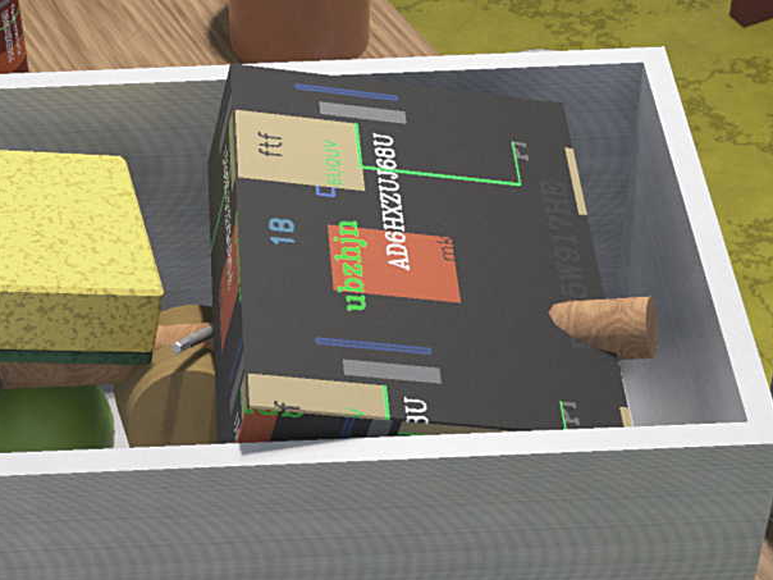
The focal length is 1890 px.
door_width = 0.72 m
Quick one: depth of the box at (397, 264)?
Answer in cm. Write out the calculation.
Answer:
Real span: about 16.2 cm
Opposite edges: (211, 254), (591, 238)
Span in the image = sqrt((591 - 211)^2 + (254 - 238)^2) = 380 px
Distance from the camera = focal length * real span / span in the image = 1890 * 16.2 / 380 = 80.6 cm
